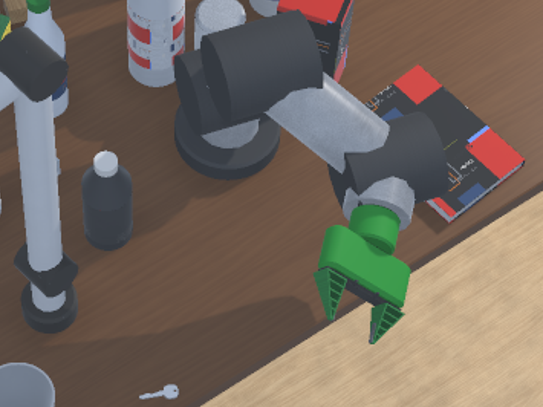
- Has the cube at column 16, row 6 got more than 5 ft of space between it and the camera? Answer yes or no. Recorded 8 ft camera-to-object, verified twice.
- Yes.
